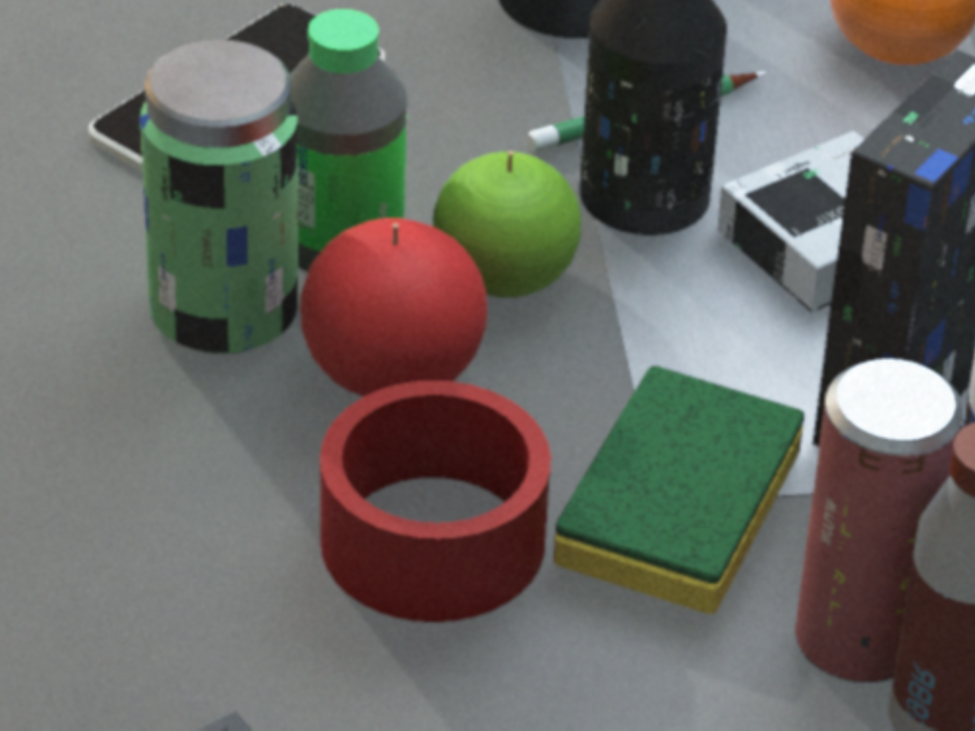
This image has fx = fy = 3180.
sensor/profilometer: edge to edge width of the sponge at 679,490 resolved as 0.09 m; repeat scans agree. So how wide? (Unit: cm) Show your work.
Real span = 9.0 cm (given)
So the width is 9.0 cm.
